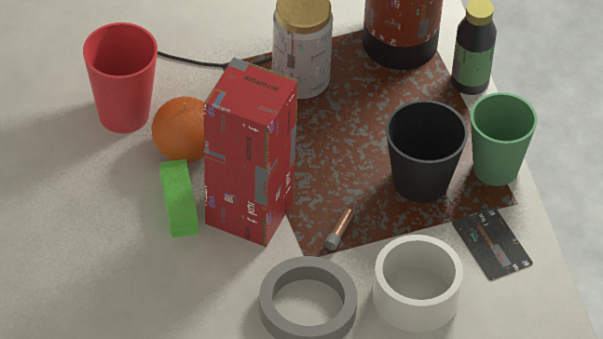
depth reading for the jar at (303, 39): 2.3 m
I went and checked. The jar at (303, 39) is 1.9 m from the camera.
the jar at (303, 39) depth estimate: 1.9 m
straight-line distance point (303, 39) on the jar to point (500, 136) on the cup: 0.2 m
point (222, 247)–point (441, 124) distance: 0.2 m
